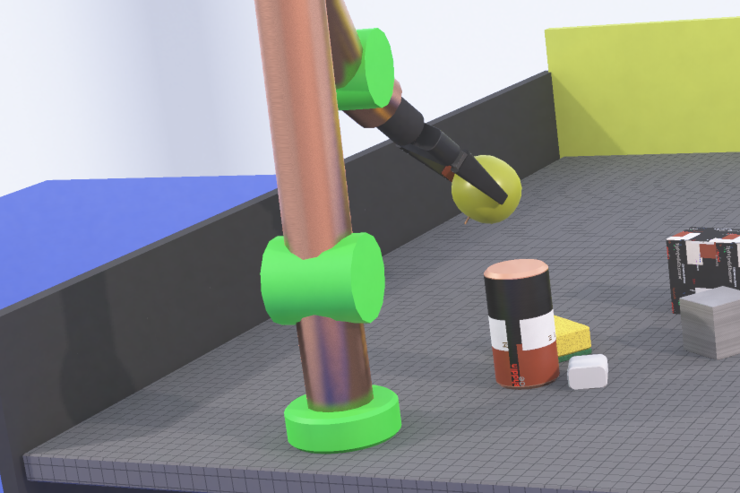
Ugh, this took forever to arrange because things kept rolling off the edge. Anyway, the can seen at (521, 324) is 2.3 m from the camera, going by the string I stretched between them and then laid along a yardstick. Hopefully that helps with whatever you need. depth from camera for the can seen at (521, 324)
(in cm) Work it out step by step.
Depth: about 230.0 cm (your figure)
So the depth is 230.0 cm.
